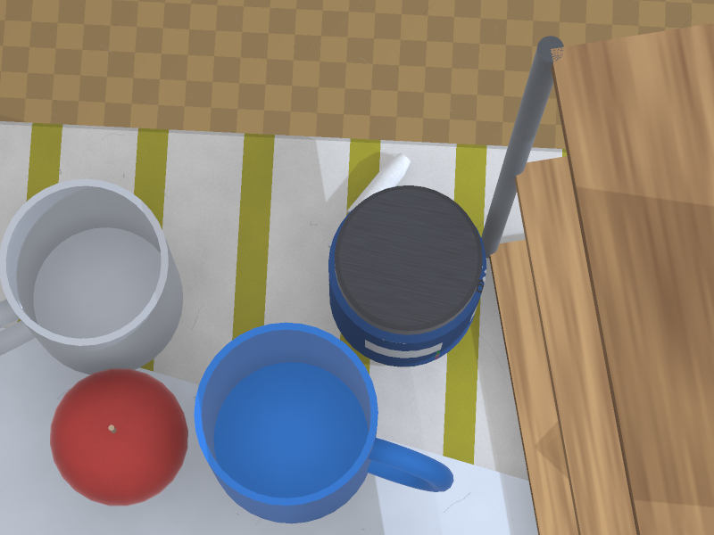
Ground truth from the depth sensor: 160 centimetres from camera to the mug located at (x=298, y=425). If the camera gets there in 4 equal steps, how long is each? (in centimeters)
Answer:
40
